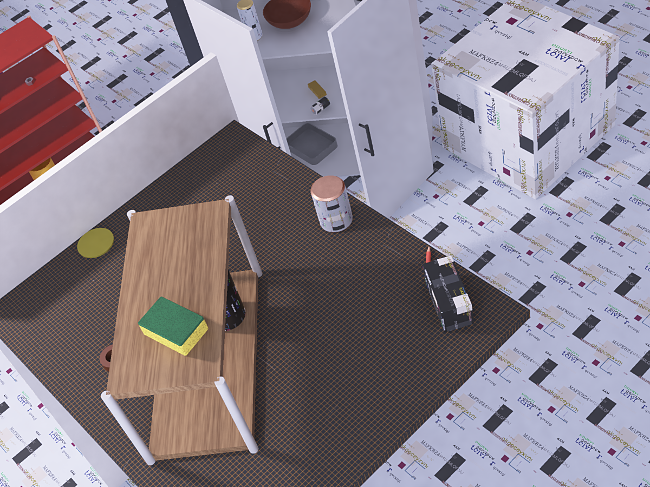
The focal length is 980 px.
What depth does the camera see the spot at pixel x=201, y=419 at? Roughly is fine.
1.9 metres
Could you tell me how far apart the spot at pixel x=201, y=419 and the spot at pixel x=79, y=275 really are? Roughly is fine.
0.5 metres
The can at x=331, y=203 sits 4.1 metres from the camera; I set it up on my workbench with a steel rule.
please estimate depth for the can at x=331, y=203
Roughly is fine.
4.1 metres
